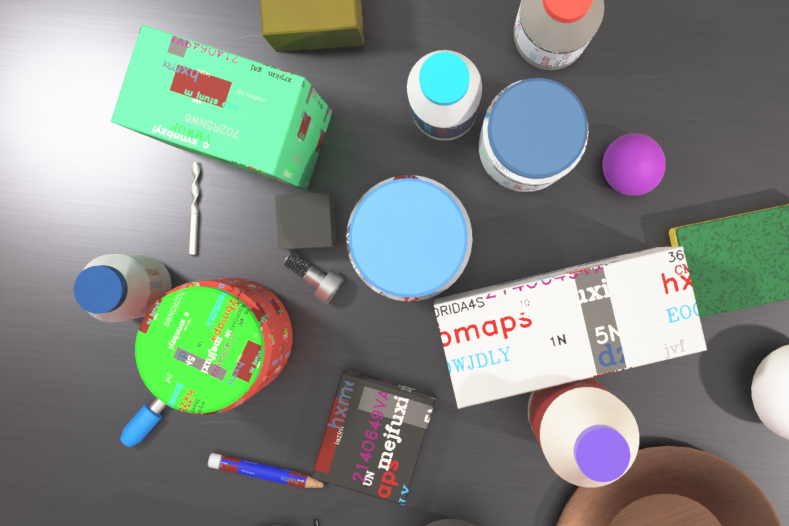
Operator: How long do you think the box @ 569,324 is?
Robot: 15.9 cm
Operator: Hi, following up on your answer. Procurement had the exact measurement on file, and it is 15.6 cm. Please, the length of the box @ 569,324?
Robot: 15.6 cm
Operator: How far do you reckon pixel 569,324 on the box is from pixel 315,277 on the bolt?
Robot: 18.4 cm
